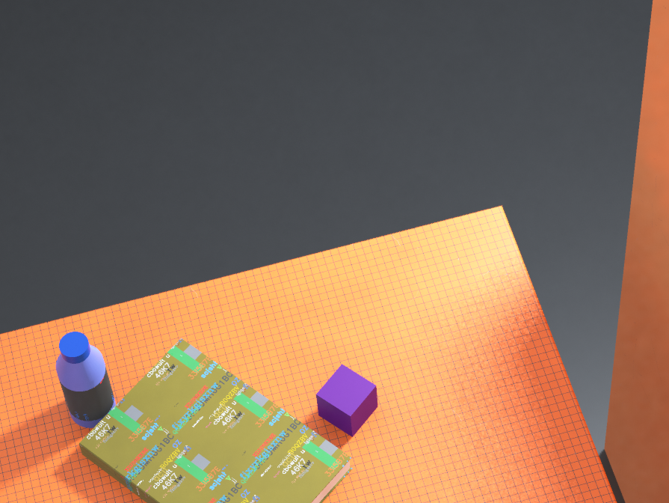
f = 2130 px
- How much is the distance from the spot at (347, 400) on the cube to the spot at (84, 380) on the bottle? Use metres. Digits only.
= 0.27
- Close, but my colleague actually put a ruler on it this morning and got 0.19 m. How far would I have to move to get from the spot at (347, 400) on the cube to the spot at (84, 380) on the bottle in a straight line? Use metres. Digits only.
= 0.19
